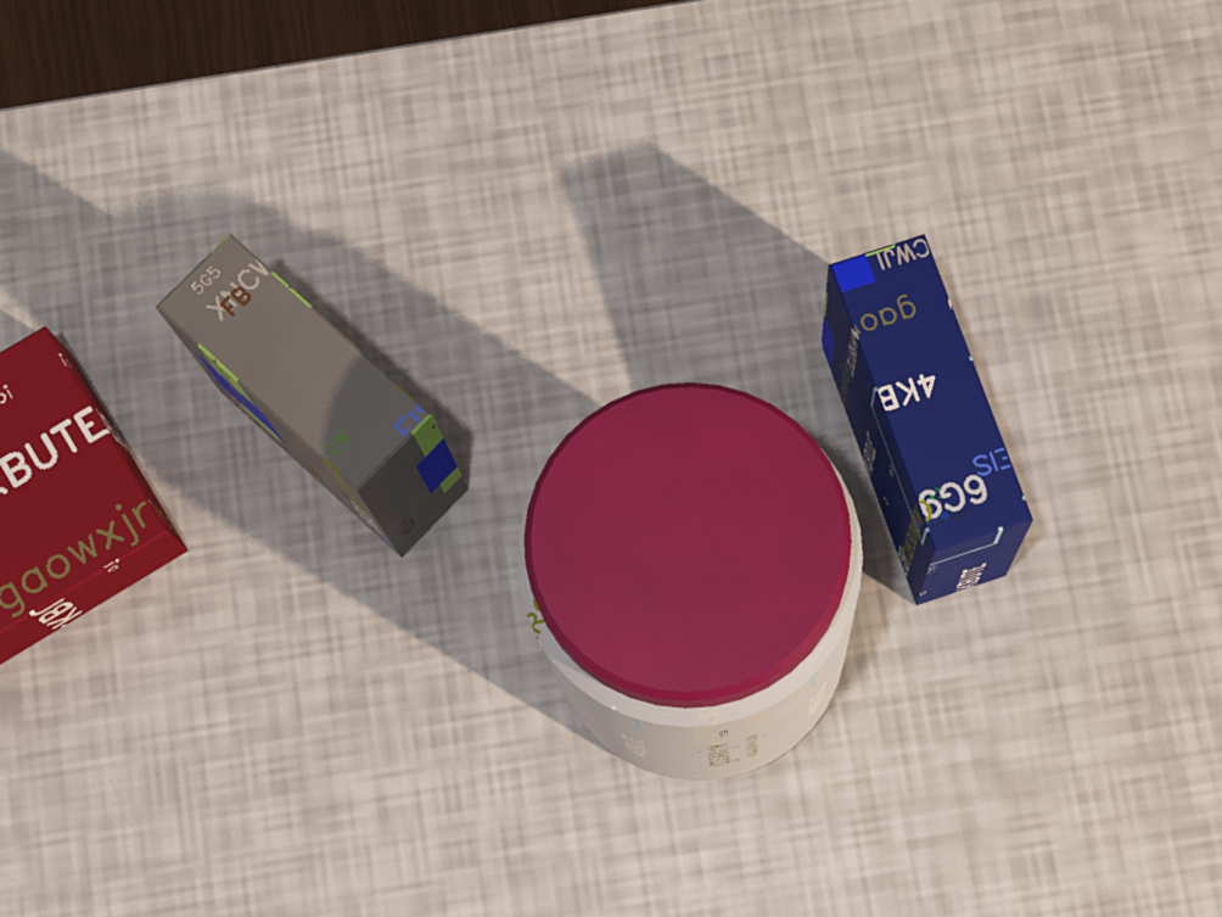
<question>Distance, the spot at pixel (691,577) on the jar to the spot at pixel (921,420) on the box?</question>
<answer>about 0.102 m</answer>
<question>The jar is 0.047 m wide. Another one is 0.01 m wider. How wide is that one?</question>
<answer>0.057 m</answer>
